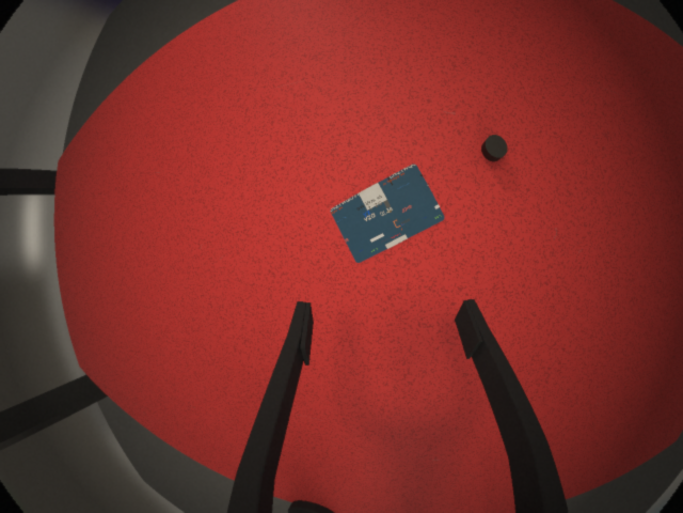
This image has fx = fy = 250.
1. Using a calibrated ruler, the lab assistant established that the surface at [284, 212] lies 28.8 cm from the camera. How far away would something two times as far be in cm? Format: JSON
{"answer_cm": 57.6}
